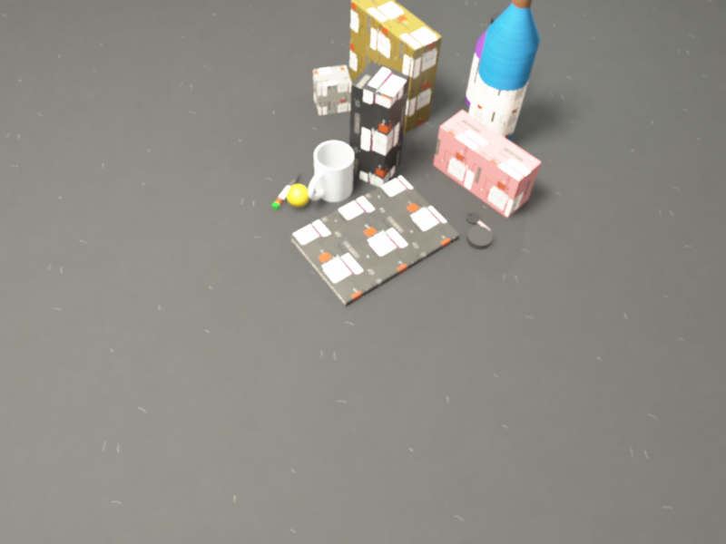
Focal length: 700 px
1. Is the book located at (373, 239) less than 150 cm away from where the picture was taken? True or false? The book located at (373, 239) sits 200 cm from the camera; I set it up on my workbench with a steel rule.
False
